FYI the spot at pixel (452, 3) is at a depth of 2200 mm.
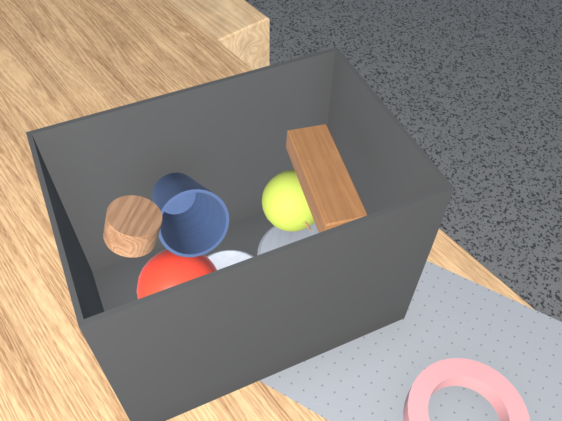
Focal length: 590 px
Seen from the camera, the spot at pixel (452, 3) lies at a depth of 2200 mm.
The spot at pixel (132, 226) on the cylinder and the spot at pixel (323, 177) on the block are 173 mm apart.
